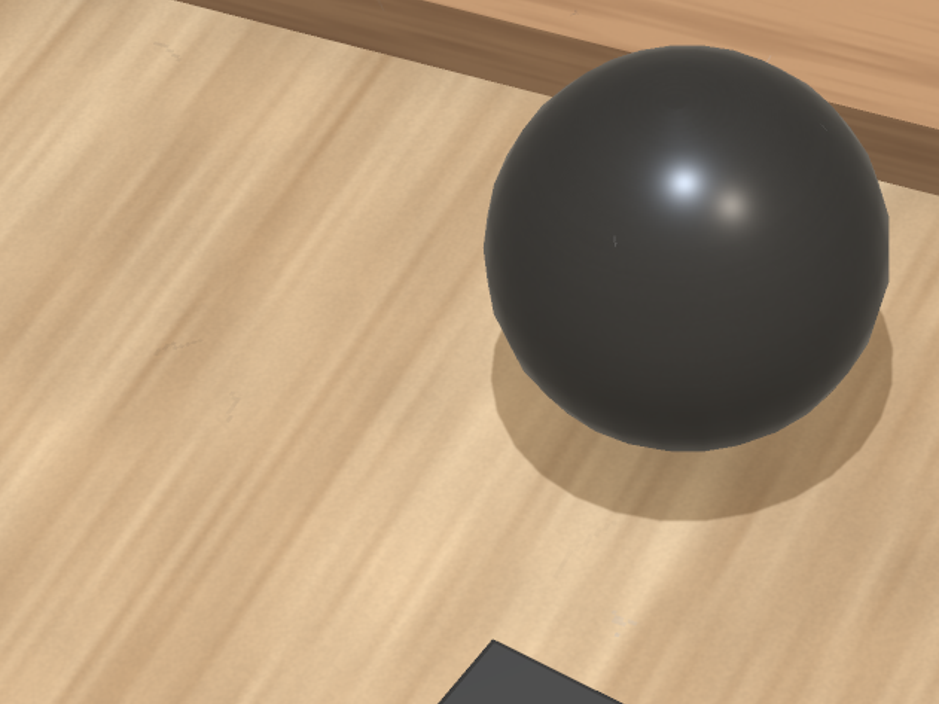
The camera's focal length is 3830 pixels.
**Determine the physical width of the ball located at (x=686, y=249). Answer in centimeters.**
5.5

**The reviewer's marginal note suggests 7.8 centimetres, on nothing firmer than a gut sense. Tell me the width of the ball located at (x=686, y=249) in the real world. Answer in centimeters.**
5.5

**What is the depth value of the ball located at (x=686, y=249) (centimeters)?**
50.7

